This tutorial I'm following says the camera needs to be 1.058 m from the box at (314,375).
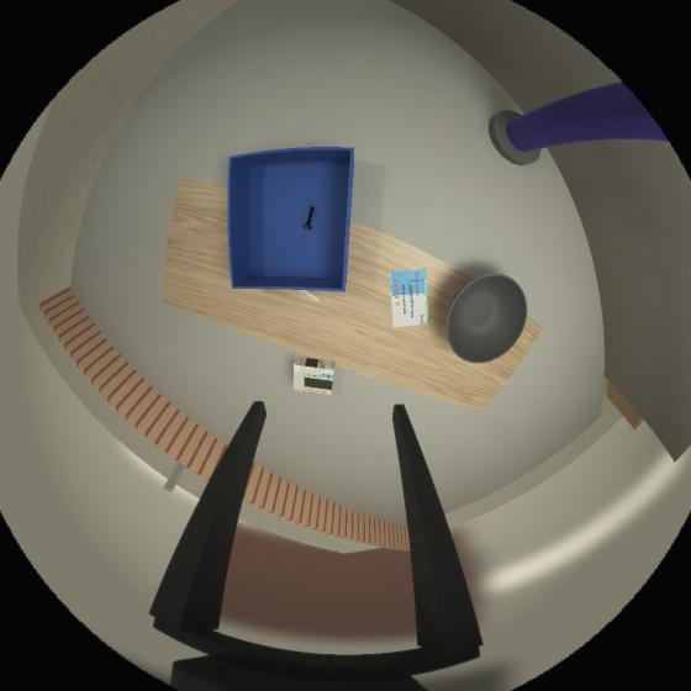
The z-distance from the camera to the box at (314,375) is 0.376 m.
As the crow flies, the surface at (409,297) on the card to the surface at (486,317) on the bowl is 0.138 m.
